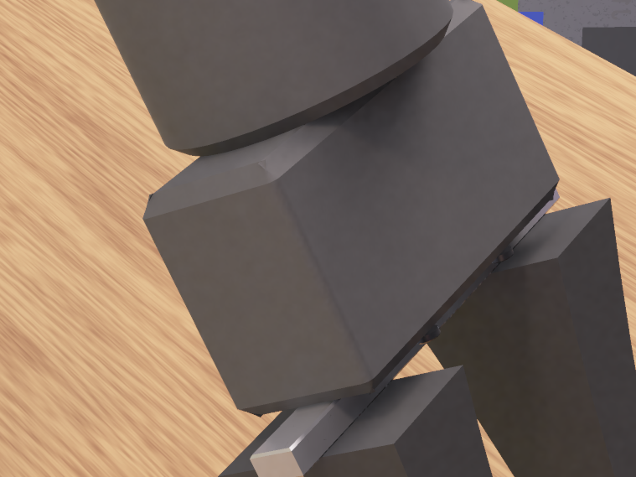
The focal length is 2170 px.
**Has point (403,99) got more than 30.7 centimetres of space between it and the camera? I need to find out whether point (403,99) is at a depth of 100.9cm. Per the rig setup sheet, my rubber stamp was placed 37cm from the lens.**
Yes

